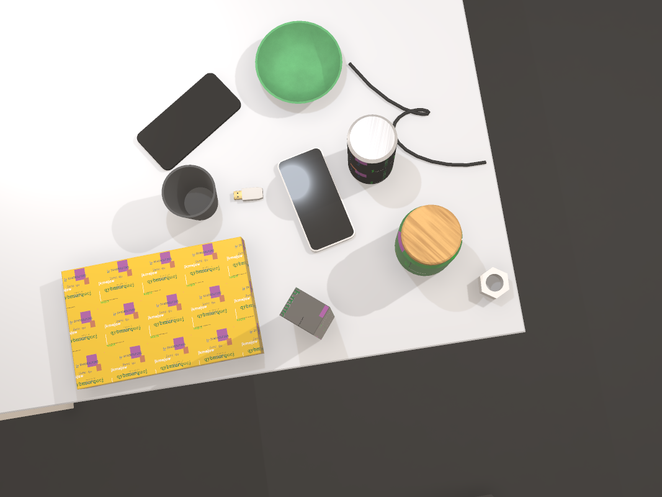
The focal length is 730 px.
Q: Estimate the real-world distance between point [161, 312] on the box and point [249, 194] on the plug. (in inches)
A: 8
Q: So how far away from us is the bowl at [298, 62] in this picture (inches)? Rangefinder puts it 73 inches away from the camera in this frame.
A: 73
